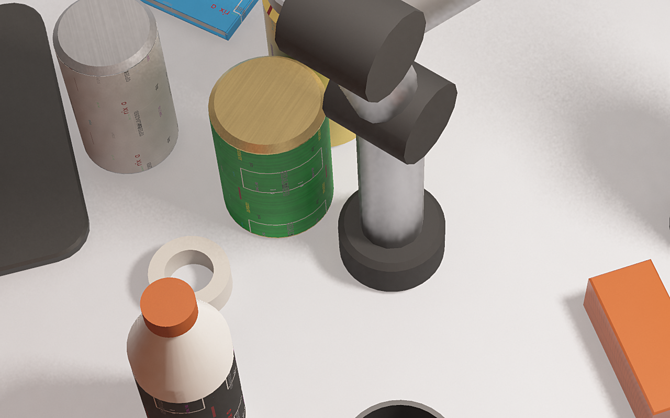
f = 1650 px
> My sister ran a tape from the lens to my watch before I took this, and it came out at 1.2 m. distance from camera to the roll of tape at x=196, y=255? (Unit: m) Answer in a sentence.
Along the camera's viewing axis, the roll of tape at x=196, y=255 is 1.071 m out.
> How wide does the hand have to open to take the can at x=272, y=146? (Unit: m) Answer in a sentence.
In reality, the can at x=272, y=146 is 0.072 m wide.
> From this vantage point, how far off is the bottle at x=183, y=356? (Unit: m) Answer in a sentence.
The z-distance from the camera to the bottle at x=183, y=356 is 0.898 m.
